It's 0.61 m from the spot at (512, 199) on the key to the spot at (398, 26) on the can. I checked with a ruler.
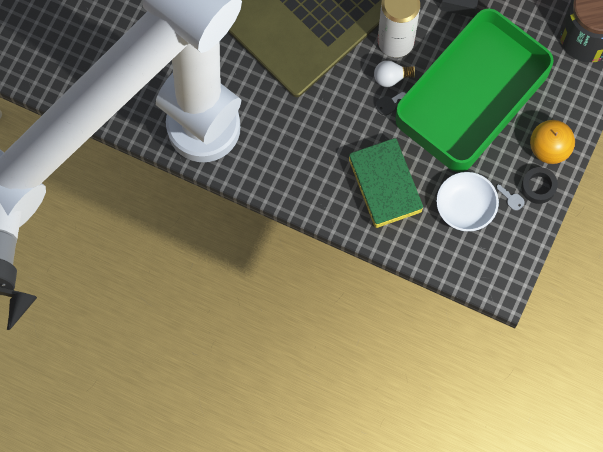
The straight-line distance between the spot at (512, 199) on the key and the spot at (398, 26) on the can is 0.61 m.
